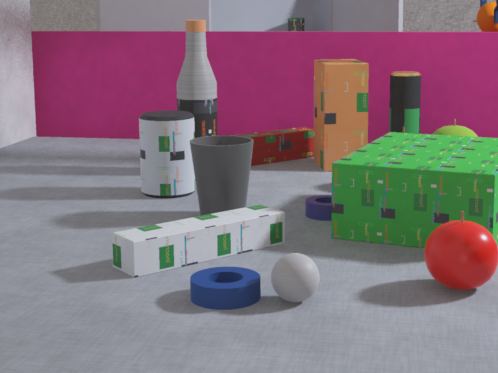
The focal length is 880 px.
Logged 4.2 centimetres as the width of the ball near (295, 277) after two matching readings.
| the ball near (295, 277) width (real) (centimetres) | 4.2 |
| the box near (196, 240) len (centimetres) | 19.2 |
